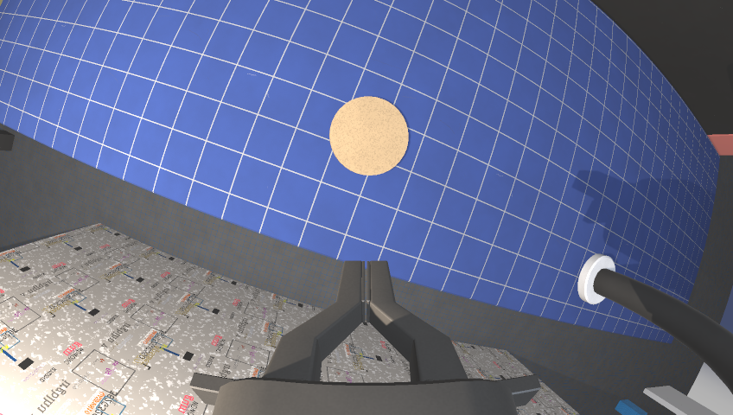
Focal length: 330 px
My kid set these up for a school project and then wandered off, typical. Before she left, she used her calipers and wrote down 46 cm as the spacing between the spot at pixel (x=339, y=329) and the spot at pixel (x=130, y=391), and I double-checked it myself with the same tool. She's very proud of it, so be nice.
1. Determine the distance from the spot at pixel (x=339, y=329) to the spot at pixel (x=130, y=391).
46 cm
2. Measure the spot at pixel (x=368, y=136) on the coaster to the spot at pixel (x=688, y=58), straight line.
67.9 cm
